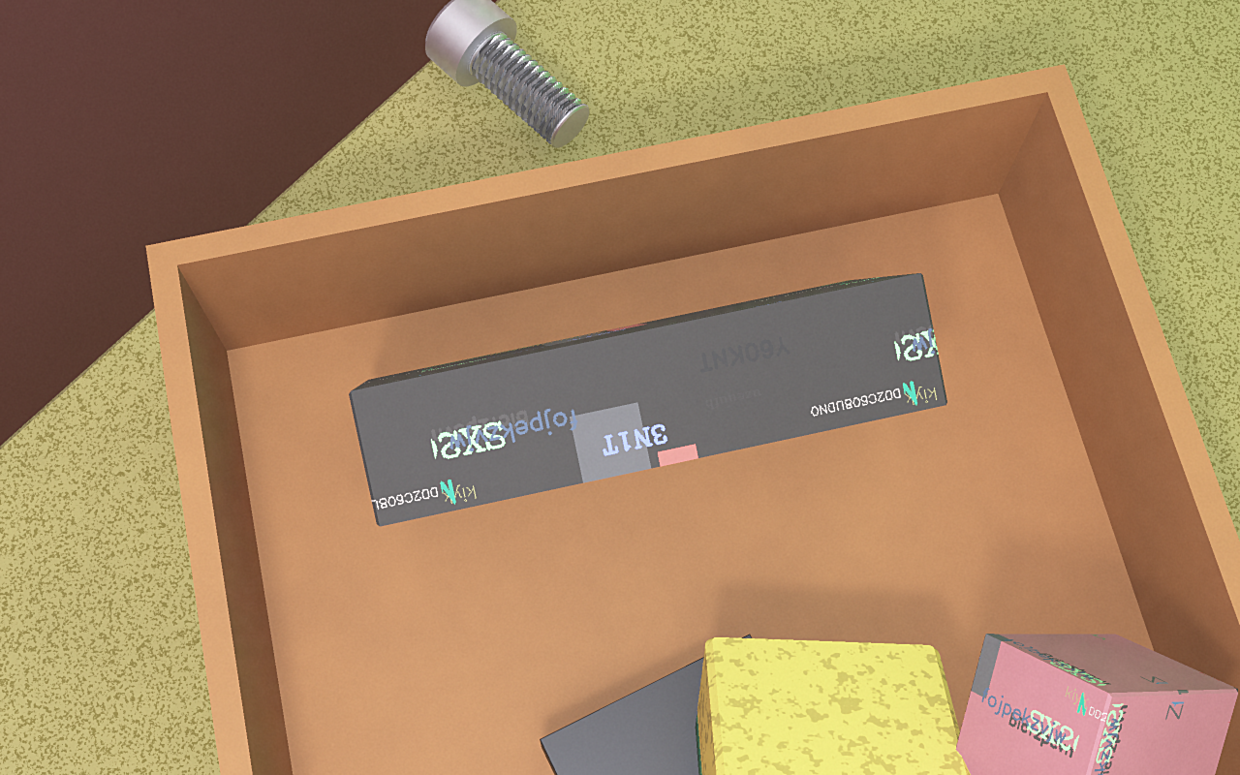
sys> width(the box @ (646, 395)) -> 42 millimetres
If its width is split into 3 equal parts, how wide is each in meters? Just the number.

0.014

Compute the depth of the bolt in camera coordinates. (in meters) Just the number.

0.604

